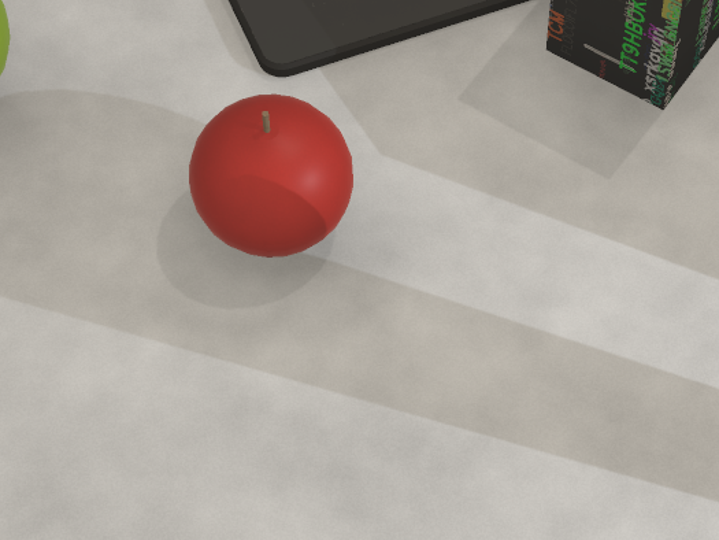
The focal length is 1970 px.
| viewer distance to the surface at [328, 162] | 74.4 centimetres |
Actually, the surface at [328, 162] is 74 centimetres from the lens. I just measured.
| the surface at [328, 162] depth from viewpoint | 74 centimetres |
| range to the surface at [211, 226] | 75.2 centimetres |
